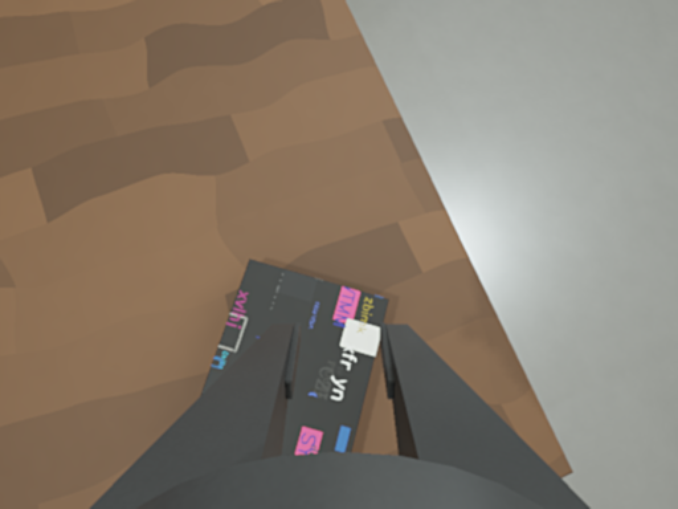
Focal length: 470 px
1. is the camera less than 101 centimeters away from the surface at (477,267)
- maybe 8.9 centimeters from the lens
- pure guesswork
no
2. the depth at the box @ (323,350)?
35.8 centimeters
